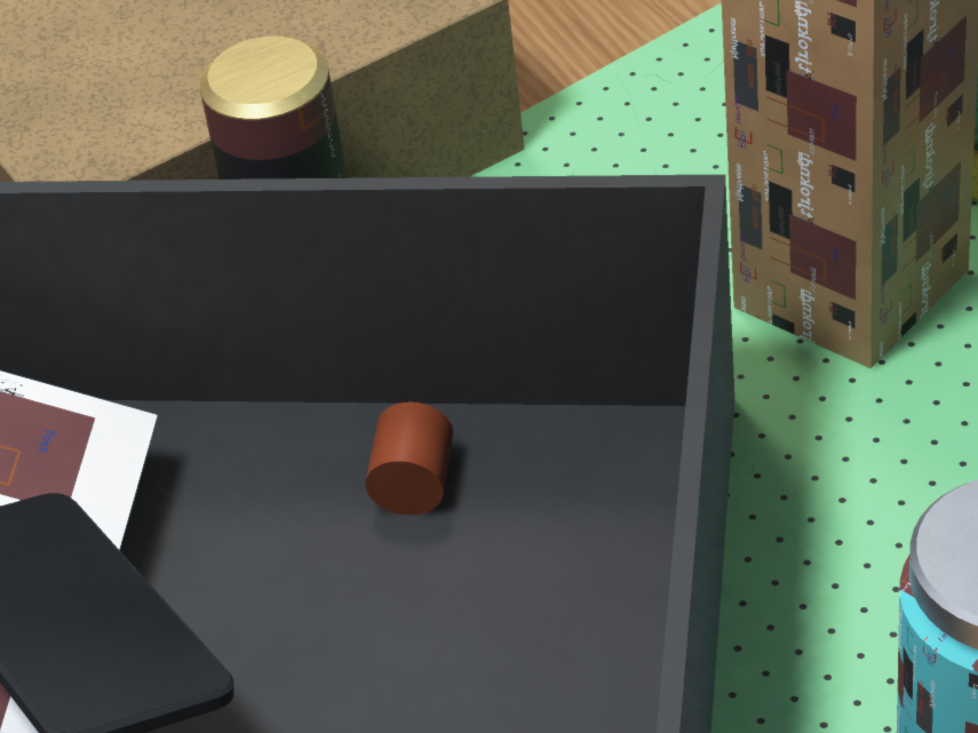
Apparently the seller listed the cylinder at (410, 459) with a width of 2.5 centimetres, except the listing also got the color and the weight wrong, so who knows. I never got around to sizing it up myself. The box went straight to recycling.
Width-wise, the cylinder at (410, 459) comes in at 3.1 centimetres.
